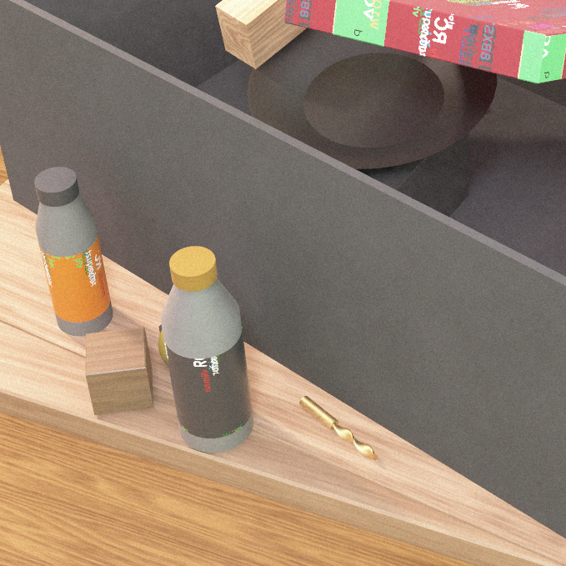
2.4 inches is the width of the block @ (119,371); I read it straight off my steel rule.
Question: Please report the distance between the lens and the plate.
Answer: Around 64.5 inches

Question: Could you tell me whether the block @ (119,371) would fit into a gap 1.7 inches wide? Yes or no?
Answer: No

